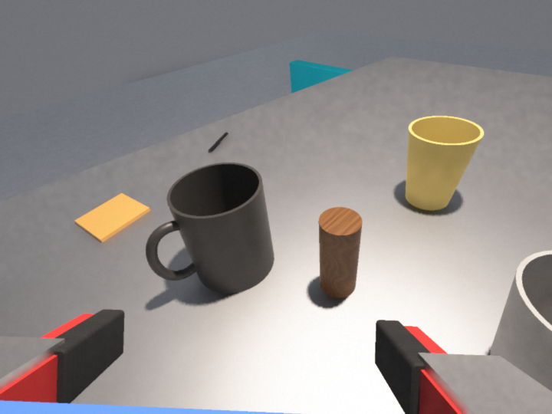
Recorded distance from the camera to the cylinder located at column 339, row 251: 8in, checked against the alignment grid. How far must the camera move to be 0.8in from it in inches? 7.2in
